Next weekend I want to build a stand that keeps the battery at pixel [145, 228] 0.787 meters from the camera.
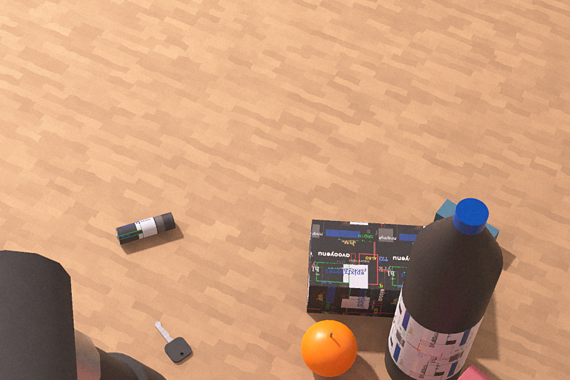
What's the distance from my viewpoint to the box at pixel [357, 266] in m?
1.203 meters

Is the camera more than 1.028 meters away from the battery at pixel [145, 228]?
yes

